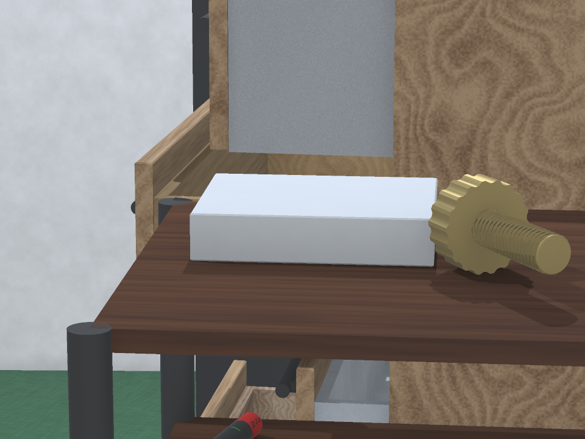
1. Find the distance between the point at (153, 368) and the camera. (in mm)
4482mm.
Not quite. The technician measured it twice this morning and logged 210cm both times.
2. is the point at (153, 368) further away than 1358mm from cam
Yes.
